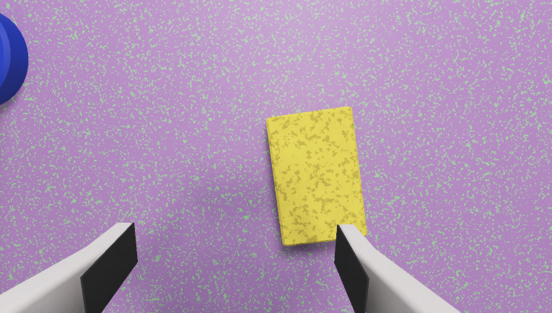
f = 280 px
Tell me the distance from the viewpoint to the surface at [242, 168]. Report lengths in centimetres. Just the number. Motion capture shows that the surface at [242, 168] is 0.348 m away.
34.8
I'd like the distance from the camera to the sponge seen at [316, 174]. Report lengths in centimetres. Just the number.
31.3
